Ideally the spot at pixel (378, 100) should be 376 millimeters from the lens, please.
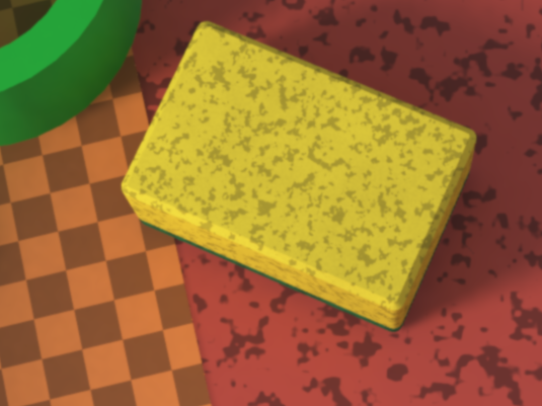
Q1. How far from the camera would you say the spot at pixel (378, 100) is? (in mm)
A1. around 474 millimeters

